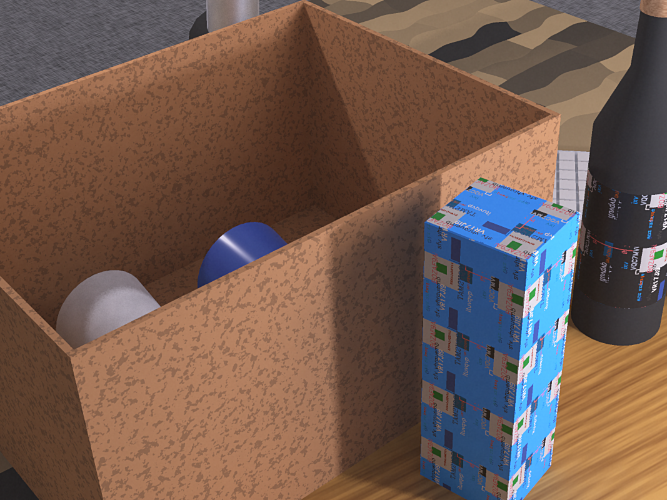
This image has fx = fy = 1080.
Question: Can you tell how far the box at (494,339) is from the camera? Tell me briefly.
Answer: The camera is 67.7 centimeters from the box at (494,339).

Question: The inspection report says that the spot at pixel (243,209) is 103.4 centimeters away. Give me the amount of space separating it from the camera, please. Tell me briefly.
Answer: 103.4 centimeters.

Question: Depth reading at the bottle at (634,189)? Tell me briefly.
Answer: Depth: 82 centimeters.

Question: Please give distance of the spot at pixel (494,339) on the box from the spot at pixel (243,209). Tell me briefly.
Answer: I get 41.4 centimeters.

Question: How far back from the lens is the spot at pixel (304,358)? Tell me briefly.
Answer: The camera is 71.4 centimeters from the spot at pixel (304,358).

